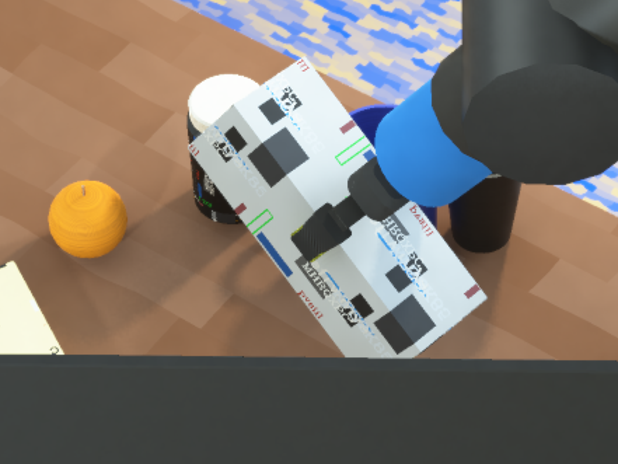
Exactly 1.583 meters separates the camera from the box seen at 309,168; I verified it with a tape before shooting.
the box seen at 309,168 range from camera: 1.583 meters.
